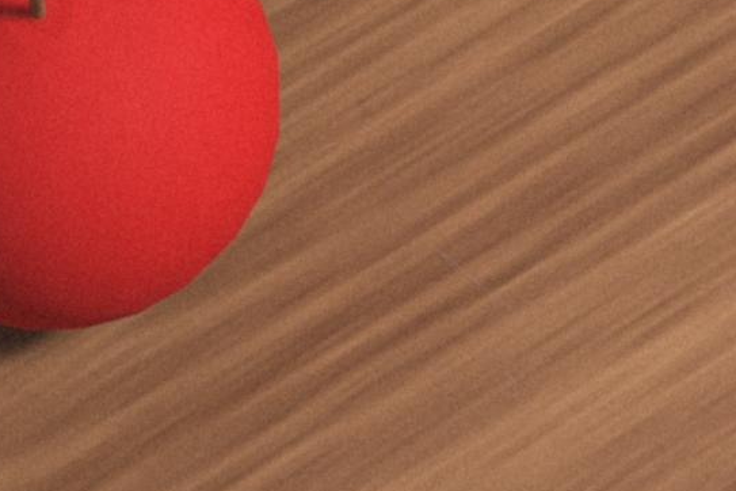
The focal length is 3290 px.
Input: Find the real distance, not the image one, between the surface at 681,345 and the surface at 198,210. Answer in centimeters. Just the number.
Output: 10.3
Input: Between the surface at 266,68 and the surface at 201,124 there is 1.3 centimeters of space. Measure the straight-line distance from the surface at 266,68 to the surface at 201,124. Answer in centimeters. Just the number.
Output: 1.3
